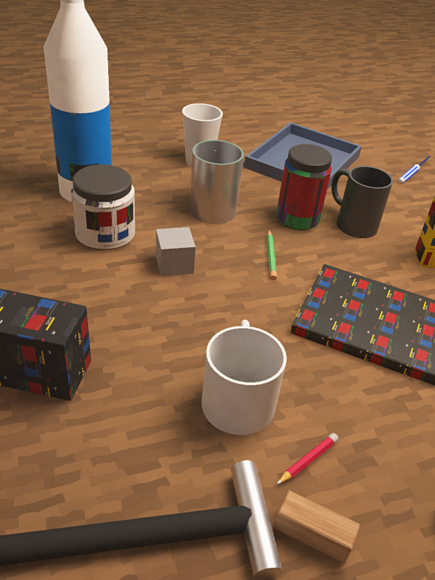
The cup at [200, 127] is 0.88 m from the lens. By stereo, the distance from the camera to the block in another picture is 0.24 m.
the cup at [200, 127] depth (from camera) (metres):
0.88
